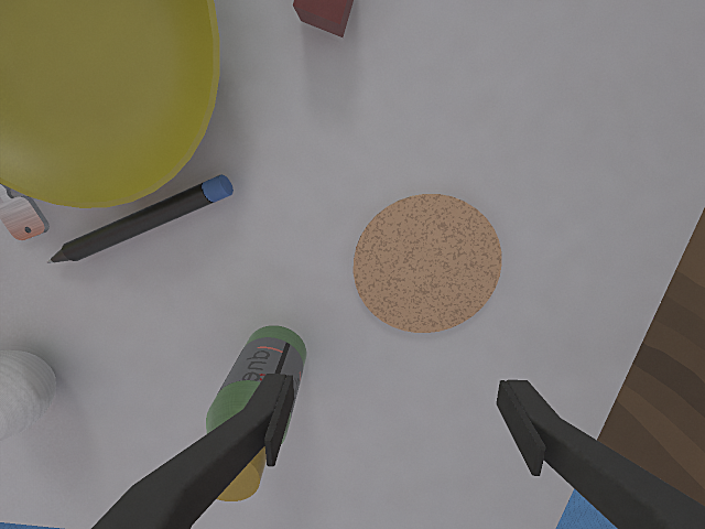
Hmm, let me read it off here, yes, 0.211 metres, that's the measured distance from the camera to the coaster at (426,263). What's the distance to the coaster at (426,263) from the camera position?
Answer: 0.211 metres
